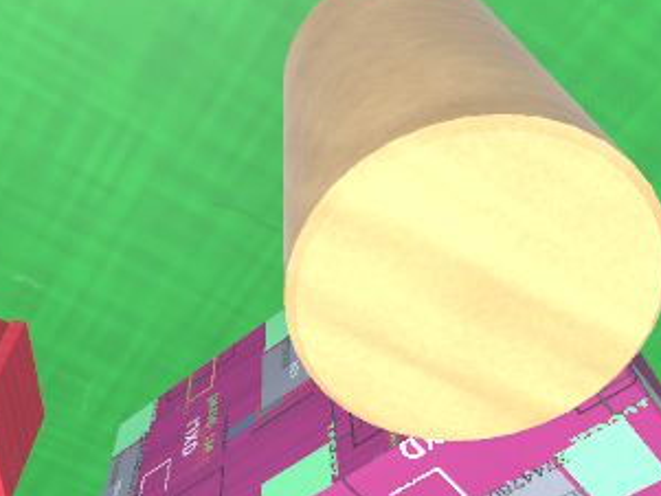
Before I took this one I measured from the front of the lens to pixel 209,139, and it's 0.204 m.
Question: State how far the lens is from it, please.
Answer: 0.204 m

